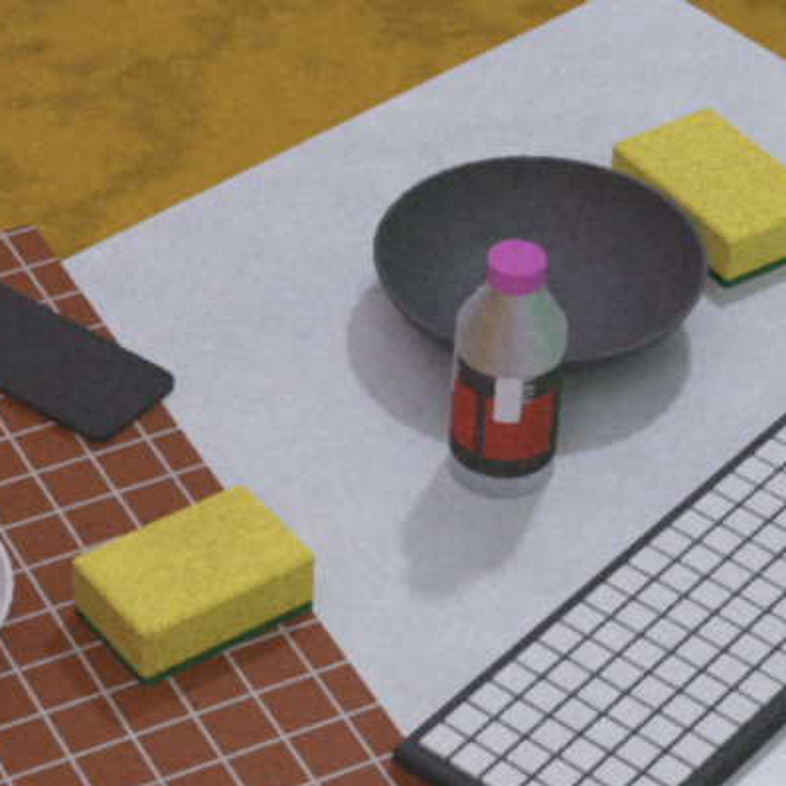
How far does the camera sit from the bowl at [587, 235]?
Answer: approx. 1.88m
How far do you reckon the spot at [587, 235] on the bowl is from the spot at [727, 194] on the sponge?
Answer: approx. 0.08m
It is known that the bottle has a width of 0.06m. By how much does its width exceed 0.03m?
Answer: 0.03m
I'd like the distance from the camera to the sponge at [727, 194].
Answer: approx. 2.02m
